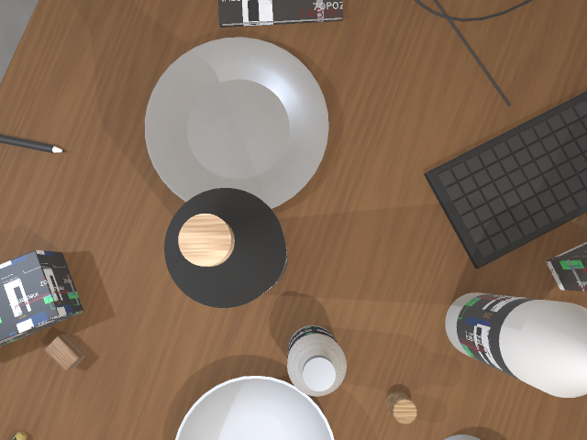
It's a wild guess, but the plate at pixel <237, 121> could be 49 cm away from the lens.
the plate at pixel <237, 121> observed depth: 59 cm
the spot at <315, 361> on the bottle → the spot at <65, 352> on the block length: 30 cm
